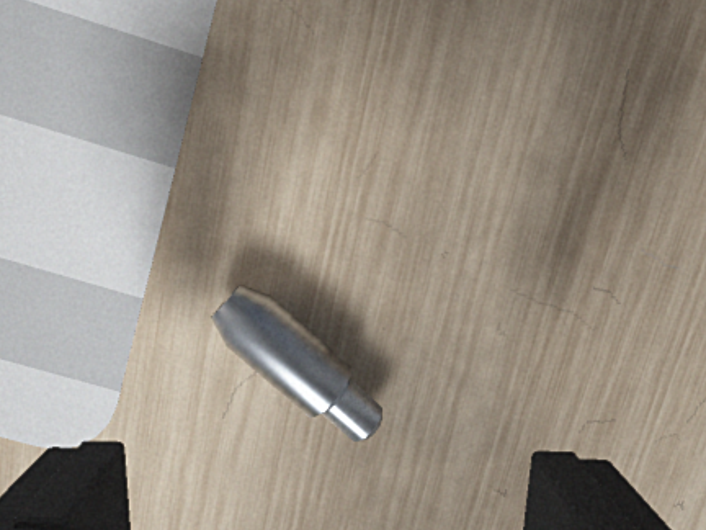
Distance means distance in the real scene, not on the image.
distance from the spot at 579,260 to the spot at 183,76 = 10.3 cm
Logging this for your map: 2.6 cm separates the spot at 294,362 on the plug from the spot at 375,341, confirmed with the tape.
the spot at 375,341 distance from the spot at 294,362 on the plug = 2.6 cm
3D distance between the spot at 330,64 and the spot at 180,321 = 7.4 cm
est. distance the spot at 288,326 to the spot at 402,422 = 4.5 cm
